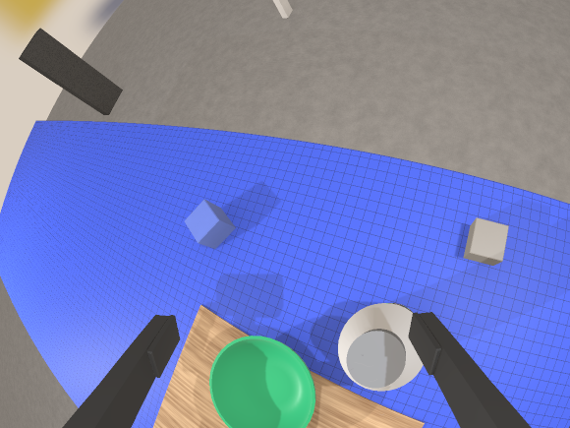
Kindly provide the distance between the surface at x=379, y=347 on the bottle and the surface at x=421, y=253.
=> ~157mm
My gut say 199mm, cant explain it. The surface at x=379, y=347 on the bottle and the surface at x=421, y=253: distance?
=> Approximately 157mm.
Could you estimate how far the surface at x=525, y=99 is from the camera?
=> 1013mm or so.
